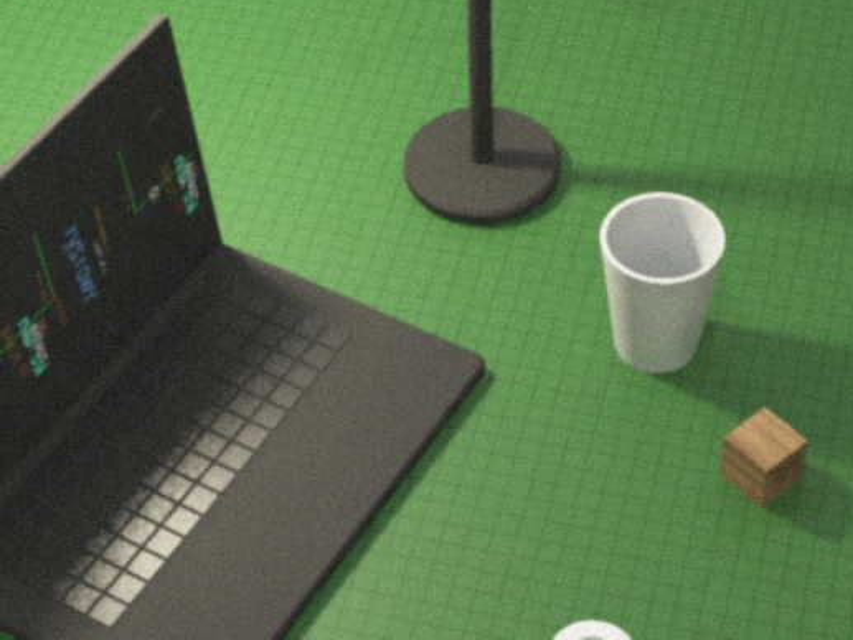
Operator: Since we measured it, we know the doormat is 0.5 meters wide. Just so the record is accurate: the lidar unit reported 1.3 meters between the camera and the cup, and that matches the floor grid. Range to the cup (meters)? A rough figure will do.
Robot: 1.3 meters
